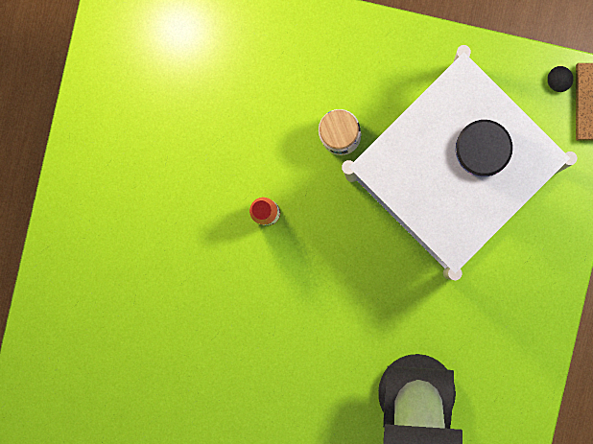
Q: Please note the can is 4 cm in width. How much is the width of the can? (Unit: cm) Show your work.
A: Actual size = 4.0 cm (given)
No estimate is needed, so the answer is 4.0 cm.
